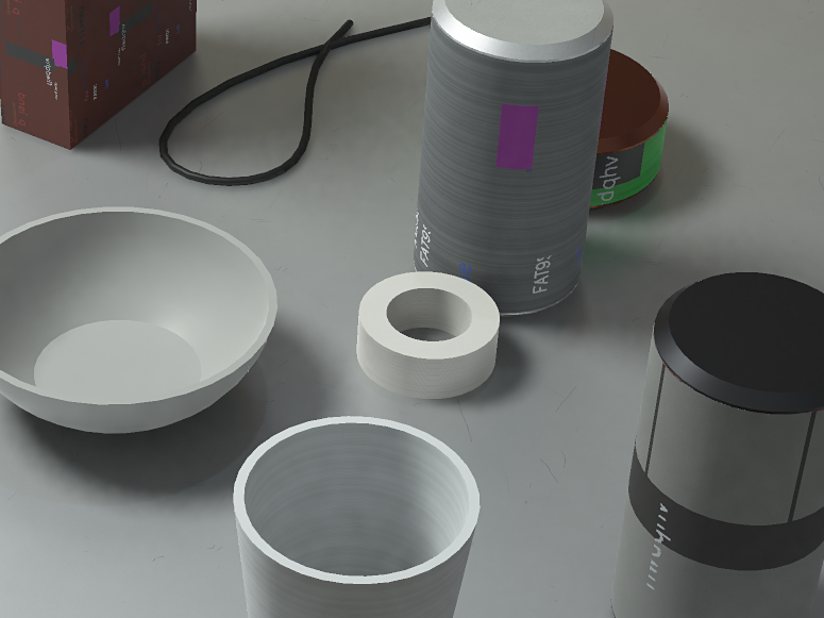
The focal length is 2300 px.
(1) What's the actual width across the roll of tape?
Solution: 51 mm
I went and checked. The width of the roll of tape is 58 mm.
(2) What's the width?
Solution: 58 mm
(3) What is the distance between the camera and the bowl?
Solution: 972 mm
